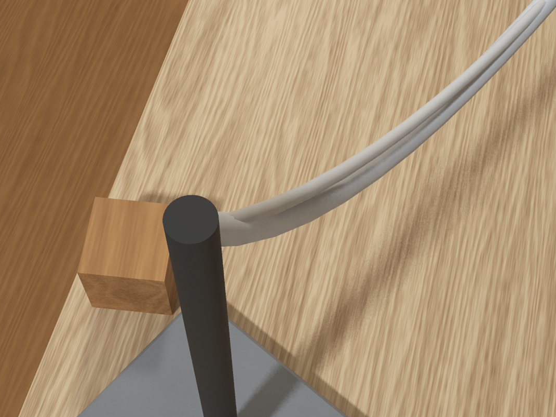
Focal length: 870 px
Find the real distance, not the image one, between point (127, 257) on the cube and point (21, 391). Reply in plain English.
A straight line from point (127, 257) on the cube to point (21, 391) would be 91.6 centimeters long.
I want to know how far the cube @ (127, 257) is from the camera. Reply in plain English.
The camera sees the cube @ (127, 257) at a depth of 41 centimeters.
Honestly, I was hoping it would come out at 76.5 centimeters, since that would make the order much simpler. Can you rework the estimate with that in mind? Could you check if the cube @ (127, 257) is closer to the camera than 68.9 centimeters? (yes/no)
Yes
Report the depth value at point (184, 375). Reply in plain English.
The camera depth at point (184, 375) is 40.9 centimeters.
